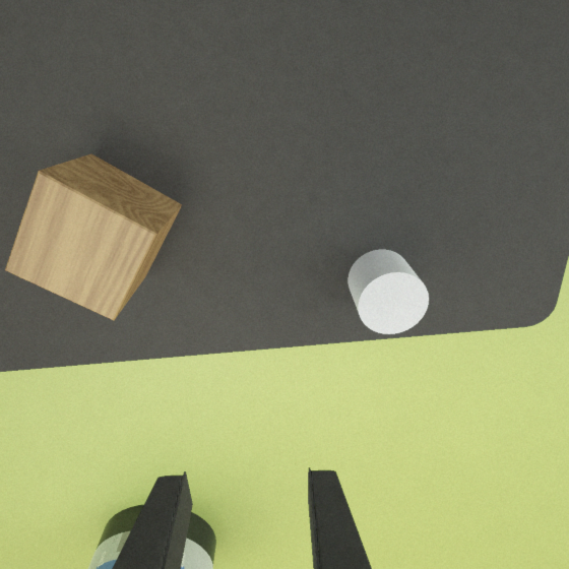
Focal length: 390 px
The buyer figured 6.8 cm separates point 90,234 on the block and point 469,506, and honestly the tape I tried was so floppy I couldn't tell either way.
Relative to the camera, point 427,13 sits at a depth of 12.2 cm.
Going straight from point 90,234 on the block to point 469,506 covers 25.1 cm.
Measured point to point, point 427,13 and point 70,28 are 11.2 cm apart.
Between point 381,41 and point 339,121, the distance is 2.7 cm.
